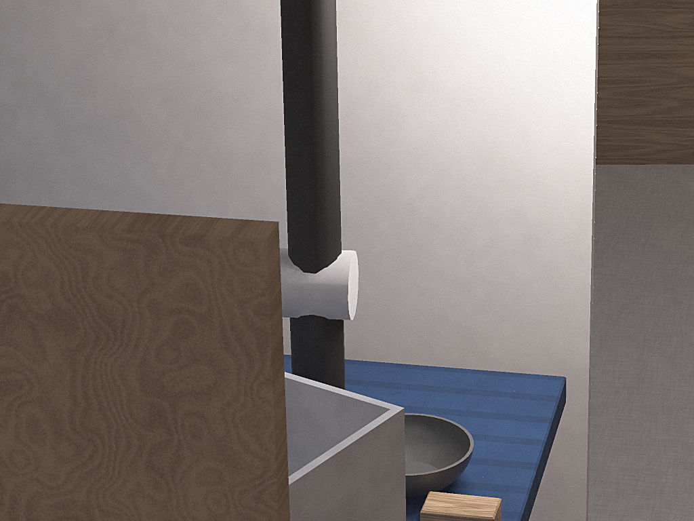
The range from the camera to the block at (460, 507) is 1.87 m.
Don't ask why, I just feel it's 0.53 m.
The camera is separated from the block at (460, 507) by 1.87 m.
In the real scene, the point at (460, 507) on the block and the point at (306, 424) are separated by 0.26 m, point to point.
